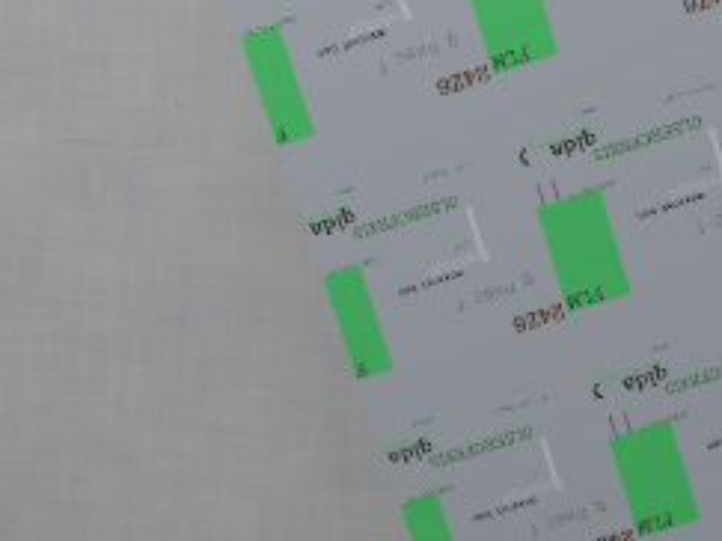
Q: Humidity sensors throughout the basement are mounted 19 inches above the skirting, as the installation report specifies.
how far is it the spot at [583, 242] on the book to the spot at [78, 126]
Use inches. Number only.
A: 5.4
